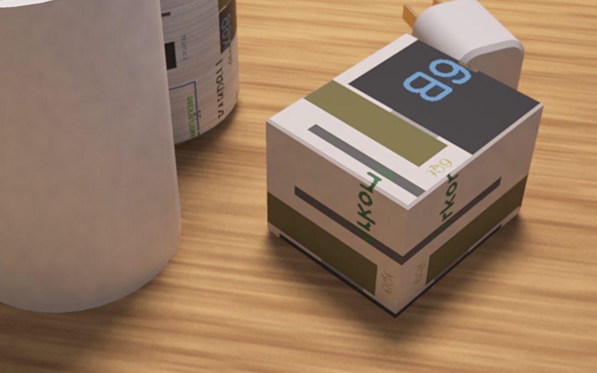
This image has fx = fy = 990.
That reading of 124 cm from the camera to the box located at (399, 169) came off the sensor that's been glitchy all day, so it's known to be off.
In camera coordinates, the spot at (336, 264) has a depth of 30 cm.
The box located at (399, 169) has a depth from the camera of 27 cm.
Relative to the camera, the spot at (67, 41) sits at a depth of 24 cm.
